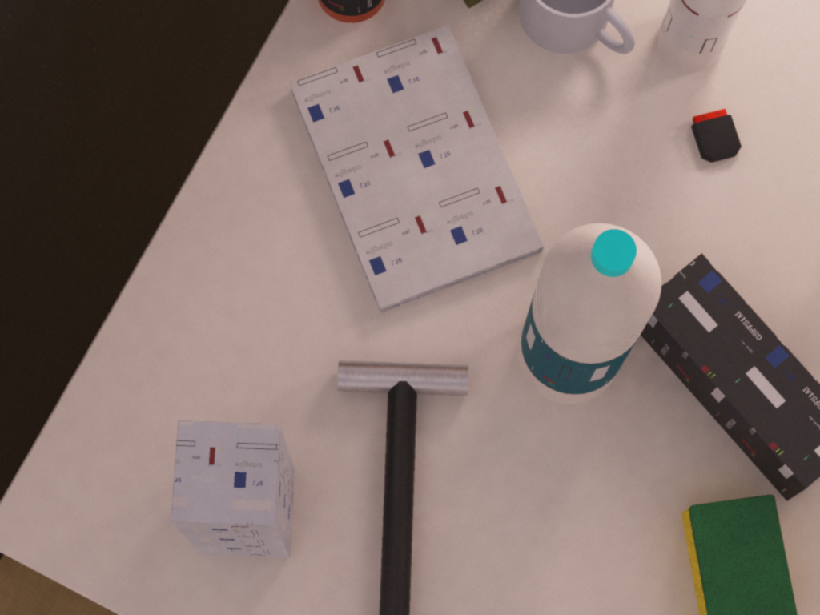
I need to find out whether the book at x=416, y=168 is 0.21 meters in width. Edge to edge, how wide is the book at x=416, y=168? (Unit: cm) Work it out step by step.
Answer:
Distance from the camera ≈ 149.0 cm
Edge pixels: (335, 199), (495, 135)
Apparent size = √((495 − 335)² + (199 − 135)²) = 172 px
Focal length ≈ 1700 px
True size = distance from the camera × apparent size / focal length = 149.0 × 172 / 1700 = 15.1 cm
